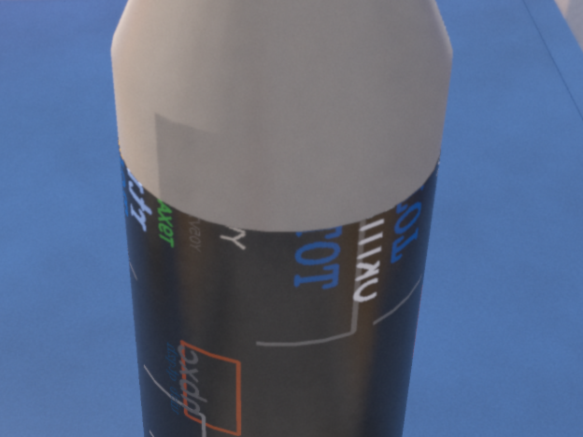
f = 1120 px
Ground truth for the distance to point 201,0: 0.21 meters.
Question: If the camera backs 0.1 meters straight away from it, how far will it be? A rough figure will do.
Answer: 0.31 meters

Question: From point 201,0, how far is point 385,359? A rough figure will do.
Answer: roughly 0.1 meters

